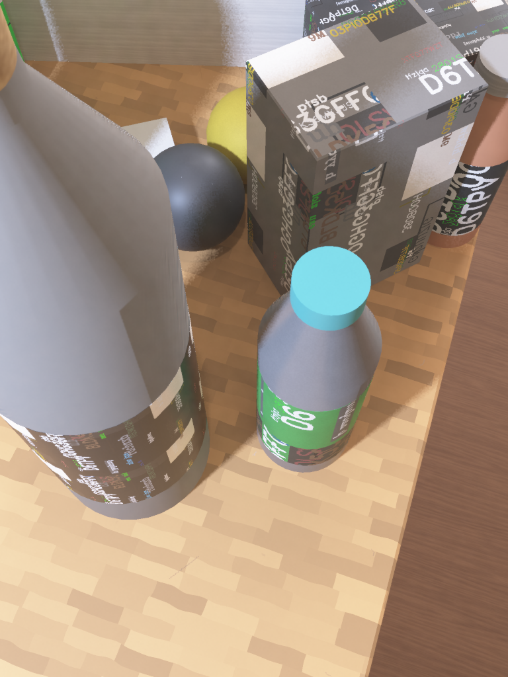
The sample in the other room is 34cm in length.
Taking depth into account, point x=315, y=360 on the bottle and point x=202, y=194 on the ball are 17.2cm apart.
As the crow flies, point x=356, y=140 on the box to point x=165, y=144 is 19.8cm.
